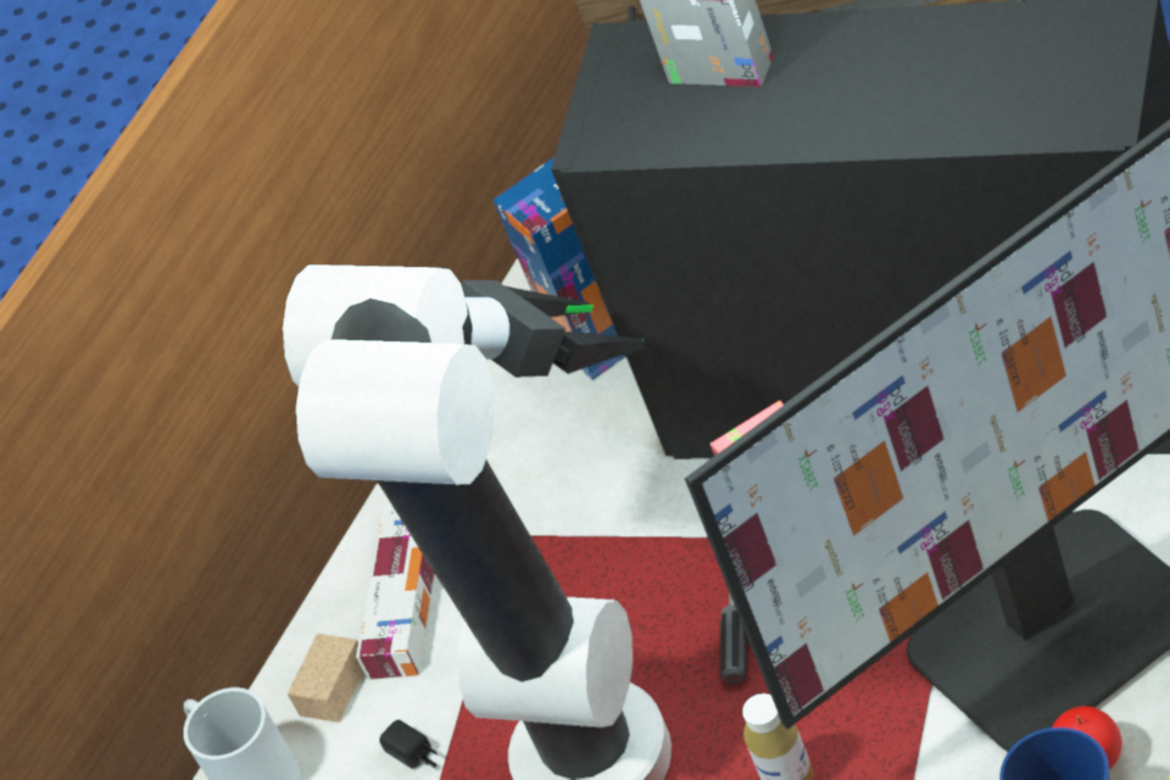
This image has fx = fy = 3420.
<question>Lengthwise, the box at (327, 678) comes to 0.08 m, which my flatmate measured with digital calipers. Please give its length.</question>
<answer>0.08 m.</answer>
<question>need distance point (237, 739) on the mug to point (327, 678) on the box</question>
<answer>0.1 m.</answer>
